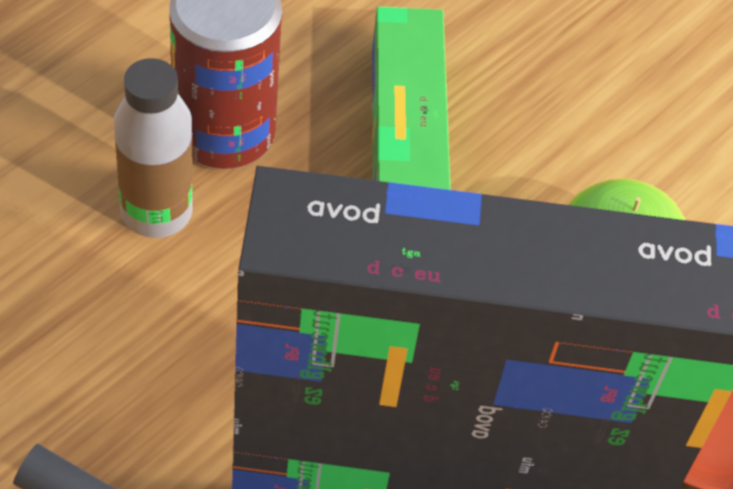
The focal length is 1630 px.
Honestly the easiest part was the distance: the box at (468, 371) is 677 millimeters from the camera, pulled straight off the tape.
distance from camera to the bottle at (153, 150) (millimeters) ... 921
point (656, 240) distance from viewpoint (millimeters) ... 656
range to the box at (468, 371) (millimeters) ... 677
